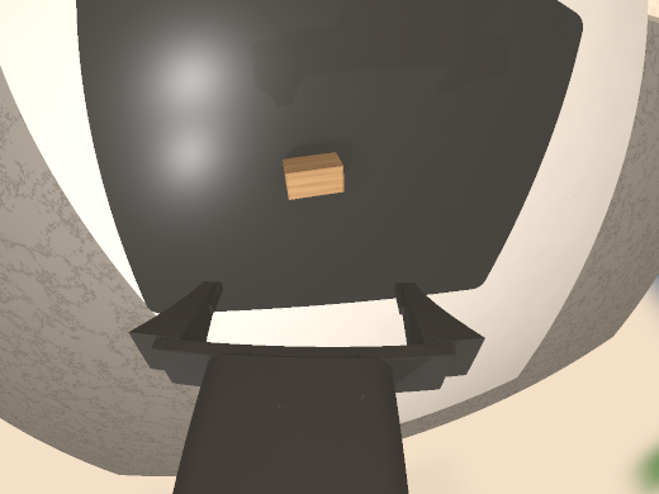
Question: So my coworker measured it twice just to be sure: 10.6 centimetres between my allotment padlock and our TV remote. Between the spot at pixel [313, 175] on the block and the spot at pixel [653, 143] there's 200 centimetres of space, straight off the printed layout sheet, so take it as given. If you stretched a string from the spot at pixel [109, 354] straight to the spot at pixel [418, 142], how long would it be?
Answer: ~157.7 centimetres

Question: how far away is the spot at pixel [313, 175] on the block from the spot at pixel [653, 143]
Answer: 200 centimetres

